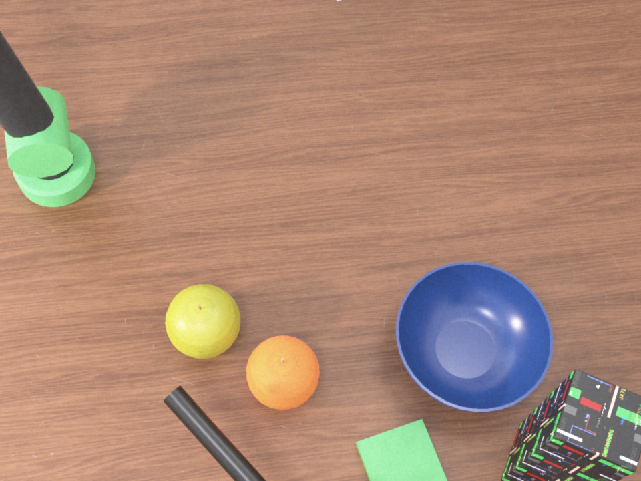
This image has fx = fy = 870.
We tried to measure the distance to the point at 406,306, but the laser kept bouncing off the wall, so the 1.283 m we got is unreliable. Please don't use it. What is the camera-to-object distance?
0.959 m
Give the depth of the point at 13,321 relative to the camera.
0.981 m
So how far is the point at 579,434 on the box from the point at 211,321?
0.386 m
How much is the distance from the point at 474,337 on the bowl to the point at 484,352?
0.021 m
